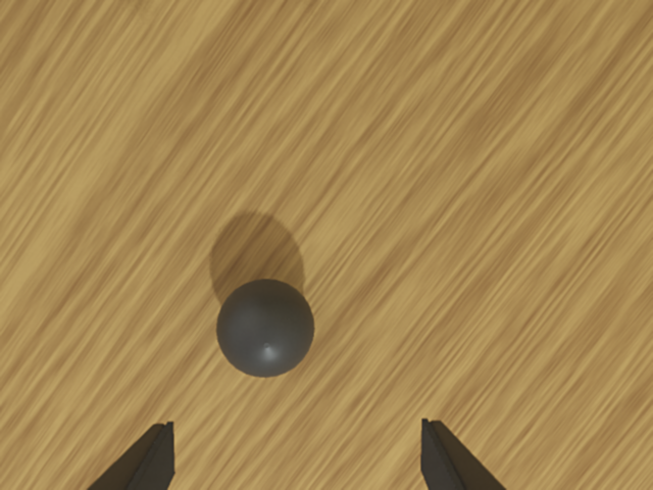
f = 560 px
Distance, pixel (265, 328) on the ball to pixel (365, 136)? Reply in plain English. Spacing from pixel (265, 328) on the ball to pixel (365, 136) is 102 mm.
The vector from pixel (265, 328) on the ball to pixel (365, 136) has a length of 102 mm.
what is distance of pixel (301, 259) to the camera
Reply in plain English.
Along the camera's viewing axis, pixel (301, 259) is 272 mm out.
